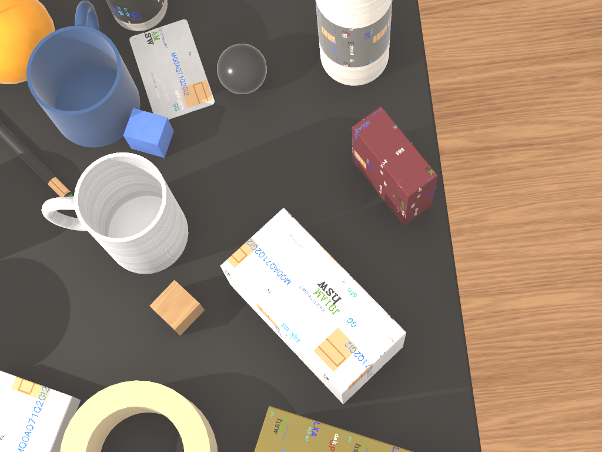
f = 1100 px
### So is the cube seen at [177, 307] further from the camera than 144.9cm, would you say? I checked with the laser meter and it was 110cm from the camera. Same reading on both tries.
No

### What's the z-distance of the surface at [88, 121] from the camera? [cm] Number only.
111.4

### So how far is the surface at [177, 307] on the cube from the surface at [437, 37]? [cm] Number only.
150.1

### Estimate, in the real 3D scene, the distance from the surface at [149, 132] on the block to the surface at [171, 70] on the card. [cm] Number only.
9.7

